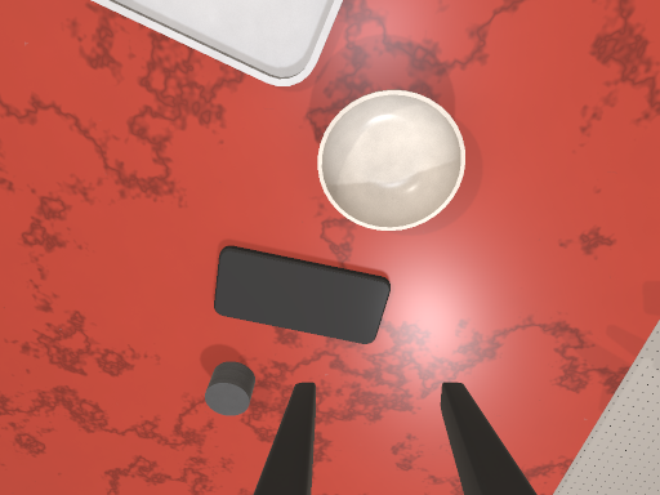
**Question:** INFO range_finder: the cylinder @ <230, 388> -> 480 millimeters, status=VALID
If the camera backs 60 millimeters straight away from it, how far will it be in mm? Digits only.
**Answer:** 540

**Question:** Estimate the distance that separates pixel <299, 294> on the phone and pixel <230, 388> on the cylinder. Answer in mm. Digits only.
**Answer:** 119

